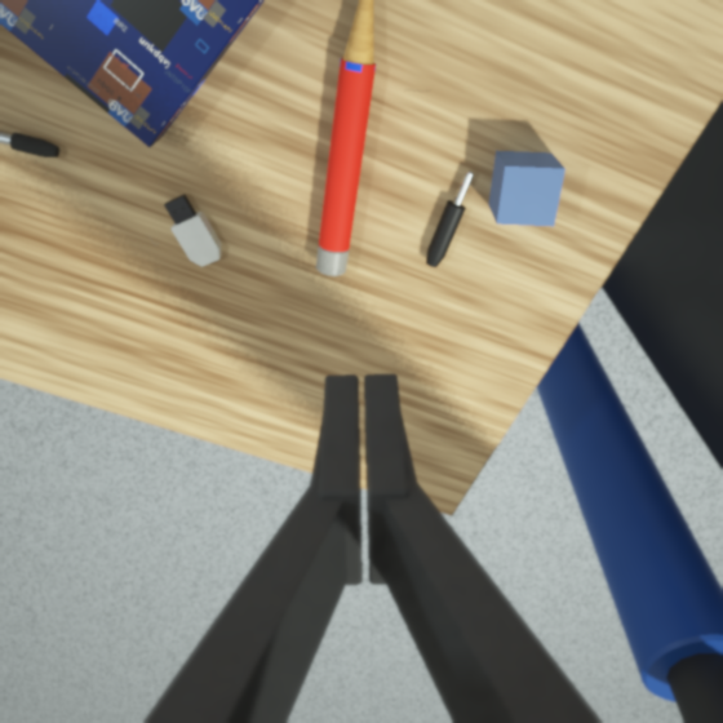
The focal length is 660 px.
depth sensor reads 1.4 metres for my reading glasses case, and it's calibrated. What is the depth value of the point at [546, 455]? Roughly 1.608 metres
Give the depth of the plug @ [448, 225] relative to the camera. Roughly 0.339 metres
